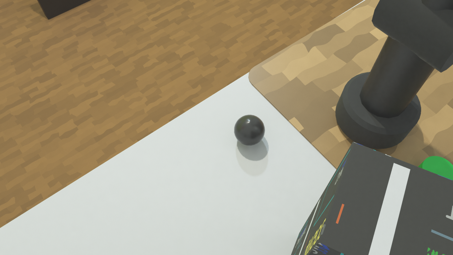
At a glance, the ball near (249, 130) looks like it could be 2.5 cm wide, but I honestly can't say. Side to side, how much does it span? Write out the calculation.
Depth ≈ 35.4 cm
Endpoints: (234, 130), (264, 130)
Size in the image = 264 - 234 = 30 px
Focal length ≈ 380 px
Actual size = depth · size in the image / focal length = 35.4 · 30 / 380 = 2.8 cm
